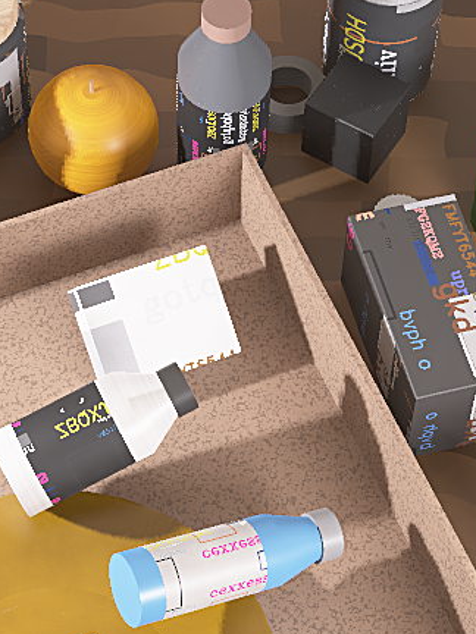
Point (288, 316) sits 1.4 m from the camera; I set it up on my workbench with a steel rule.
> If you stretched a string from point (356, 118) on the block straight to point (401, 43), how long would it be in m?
0.06
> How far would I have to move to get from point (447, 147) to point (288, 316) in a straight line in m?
0.18
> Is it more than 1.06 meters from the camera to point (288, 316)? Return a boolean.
true
